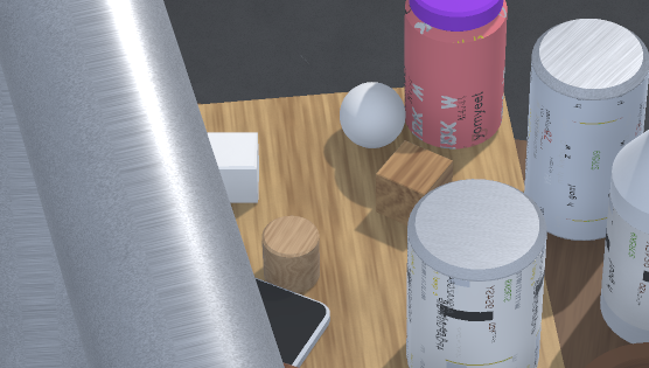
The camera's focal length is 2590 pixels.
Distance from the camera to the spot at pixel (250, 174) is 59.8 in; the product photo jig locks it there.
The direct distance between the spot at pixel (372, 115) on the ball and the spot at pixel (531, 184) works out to 4.2 in.
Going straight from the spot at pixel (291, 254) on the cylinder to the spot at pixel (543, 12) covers 59.9 in.
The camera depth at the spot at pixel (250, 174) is 59.8 in.
